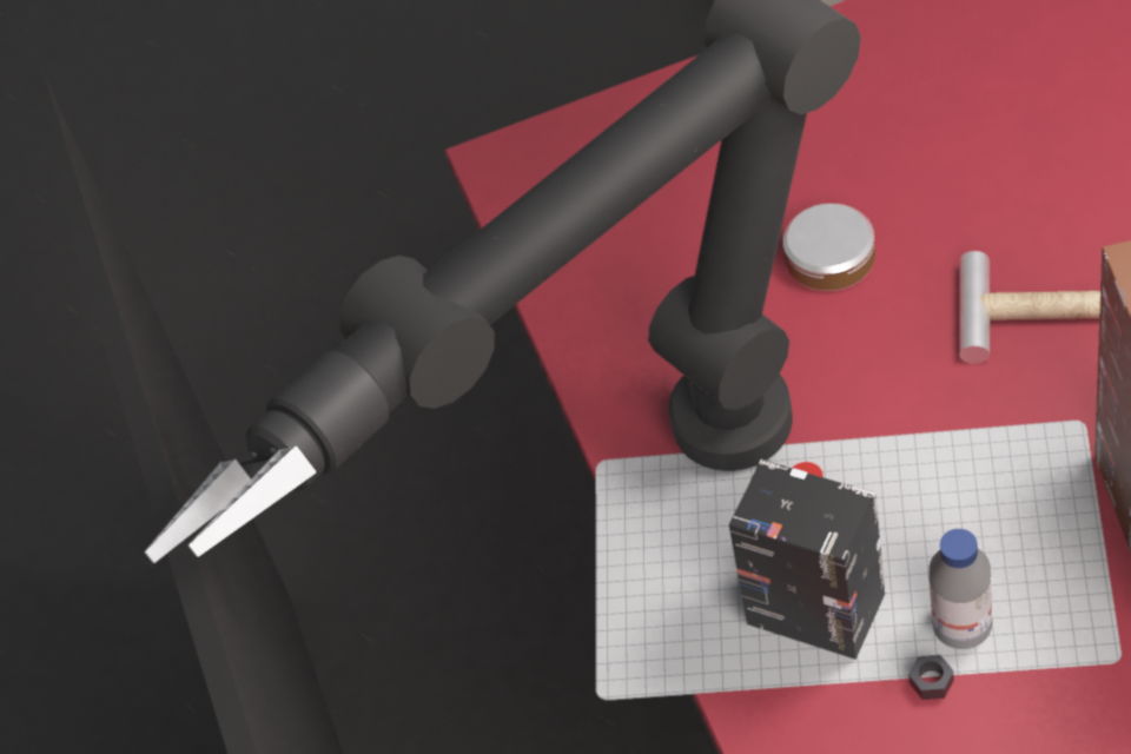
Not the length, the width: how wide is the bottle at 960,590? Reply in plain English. In reality, the bottle at 960,590 is 0.05 m wide.
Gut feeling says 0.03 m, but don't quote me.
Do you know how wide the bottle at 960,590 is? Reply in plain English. The physical width of the bottle at 960,590 comes out to 0.05 m.
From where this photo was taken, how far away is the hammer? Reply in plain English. Seen from the camera, the hammer lies at a depth of 2.16 m.
